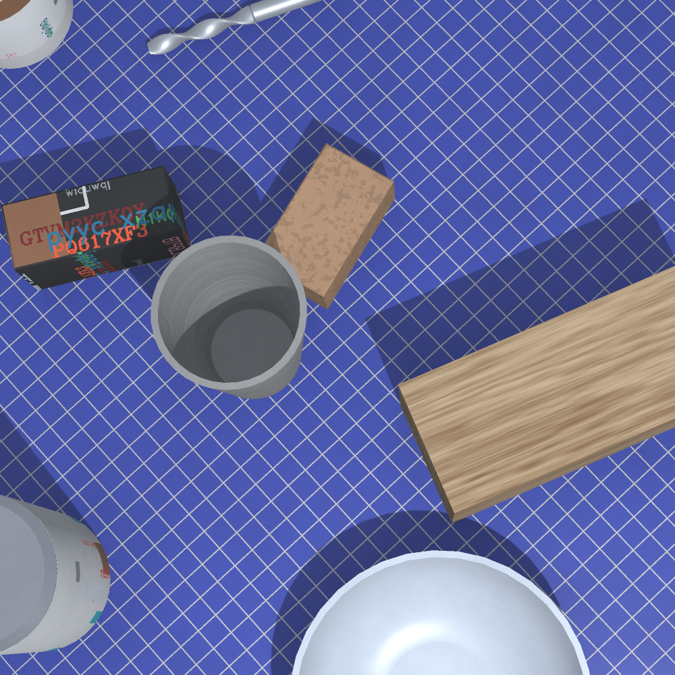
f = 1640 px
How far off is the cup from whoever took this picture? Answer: 31.2 inches
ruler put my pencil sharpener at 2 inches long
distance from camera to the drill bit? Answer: 32 inches
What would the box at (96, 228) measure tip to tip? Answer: 3.3 inches
